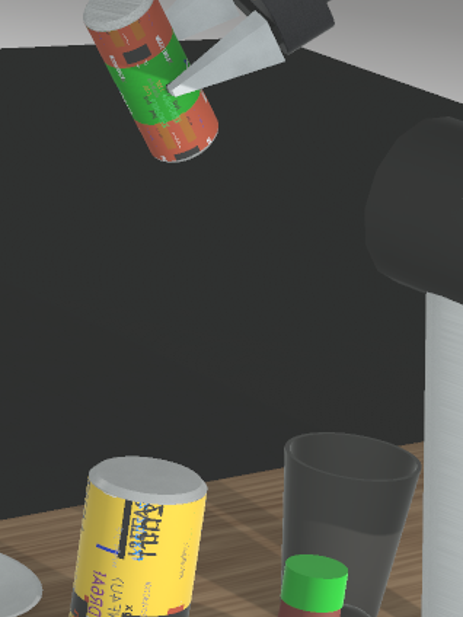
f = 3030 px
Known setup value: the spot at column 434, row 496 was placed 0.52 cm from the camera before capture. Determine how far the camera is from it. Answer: Roughly 117.2 cm. The 0.52 cm figure must have the wrong number or unit.
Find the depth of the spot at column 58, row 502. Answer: roughly 448 cm
